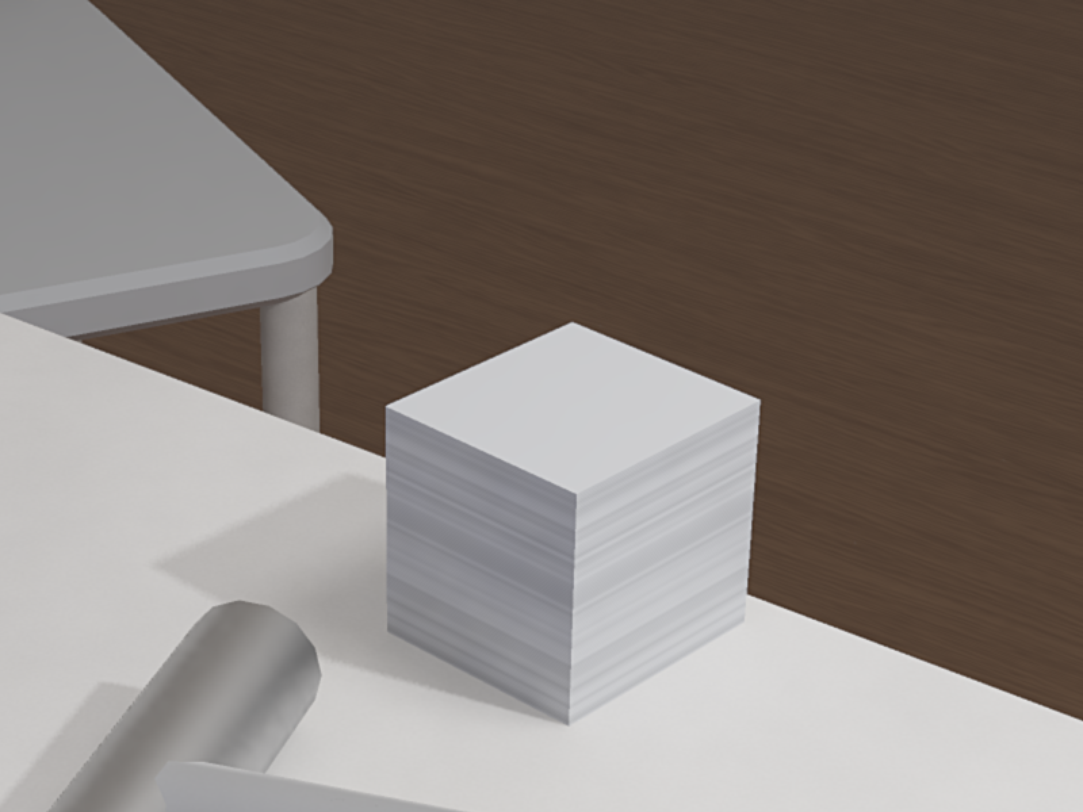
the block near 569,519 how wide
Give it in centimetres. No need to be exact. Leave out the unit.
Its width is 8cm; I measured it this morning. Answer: 8
